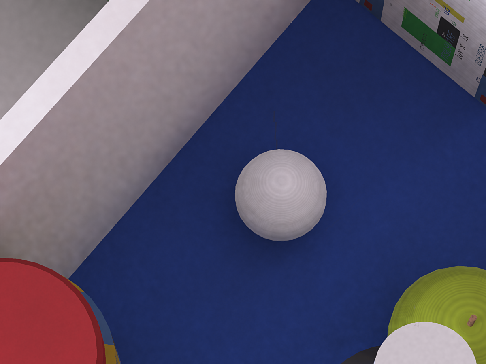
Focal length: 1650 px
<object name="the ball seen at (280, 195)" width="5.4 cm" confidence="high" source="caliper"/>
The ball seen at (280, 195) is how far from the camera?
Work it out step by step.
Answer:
Real size = 5.4 cm (as stated)
Endpoints: (247, 164), (314, 226)
Size in the image = √((314 − 247)² + (226 − 164)²) = 91 px
Distance = focal length × real size / size in the image = 1650 × 5.4 / 91 = 97.9 cm
